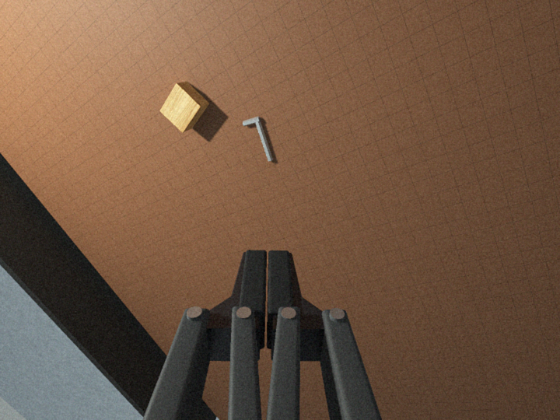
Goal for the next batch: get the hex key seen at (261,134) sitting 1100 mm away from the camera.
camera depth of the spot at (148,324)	693 mm
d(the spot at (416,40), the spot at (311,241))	283 mm
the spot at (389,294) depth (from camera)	467 mm
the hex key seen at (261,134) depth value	398 mm
